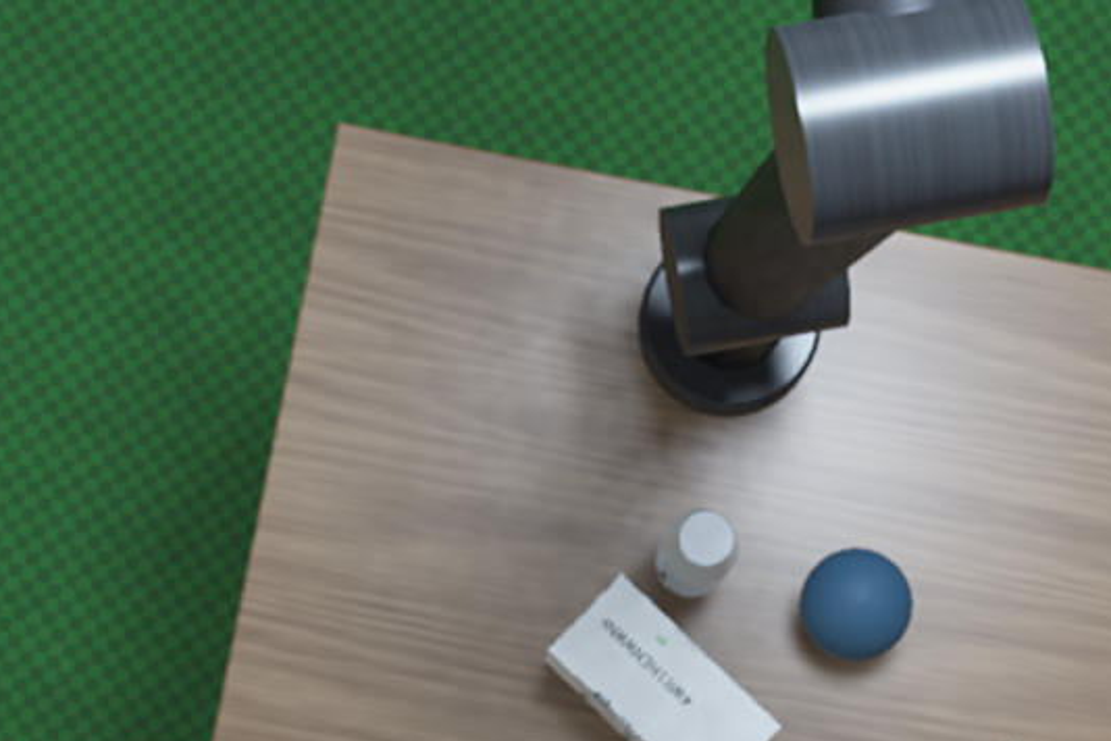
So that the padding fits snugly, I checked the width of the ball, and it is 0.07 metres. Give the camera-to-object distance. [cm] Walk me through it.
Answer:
Physical size ≈ 7.0 cm (as stated)
Edge pixels: (816, 565), (896, 644)
Size in the image = √((896 - 816)² + (644 - 565)²) = 112 px
Focal length ≈ 3020 px
Distance = focal length × physical size / size in the image = 3020 × 7.0 / 112 = 188.8 cm
